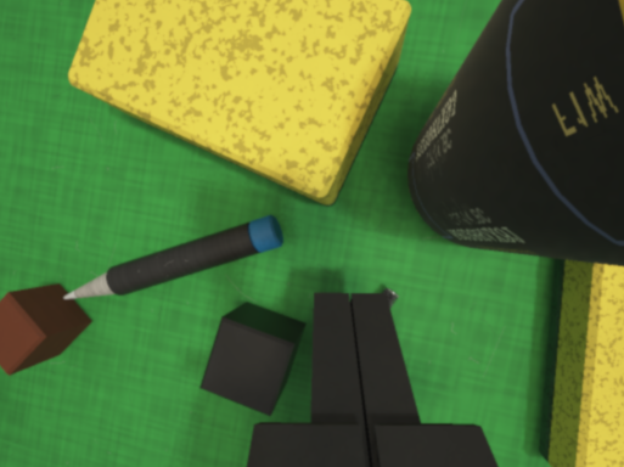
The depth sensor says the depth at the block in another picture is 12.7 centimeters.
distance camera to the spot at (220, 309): 15.6 centimeters
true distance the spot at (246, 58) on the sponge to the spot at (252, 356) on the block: 10.9 centimeters
